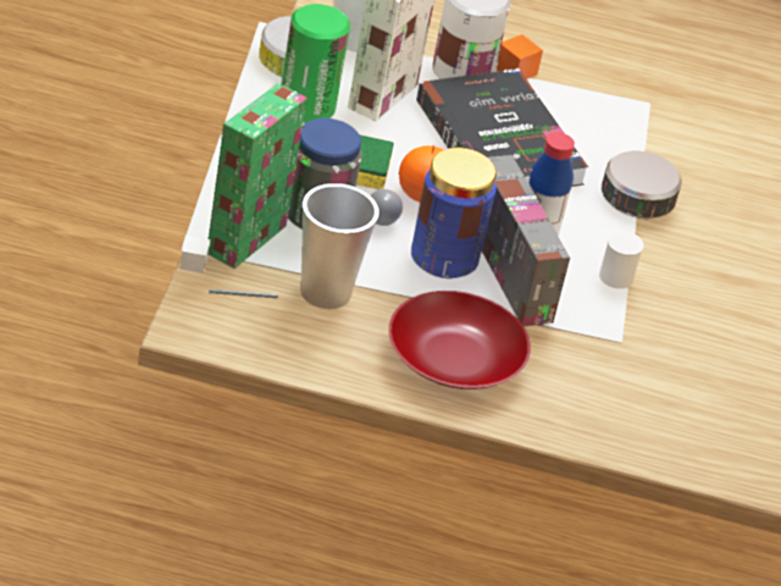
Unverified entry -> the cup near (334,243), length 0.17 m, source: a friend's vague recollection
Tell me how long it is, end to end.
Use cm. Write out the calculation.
Depth: about 252.2 cm
Endpoints: (336, 308), (341, 184)
Size in the image = sqrt((341 - 336)^2 + (308 - 184)^2) = 124 px
Focal length: about 2480 px
Actual size = depth * size in the image / focal length = 252.2 * 124 / 2480 = 12.6 cm
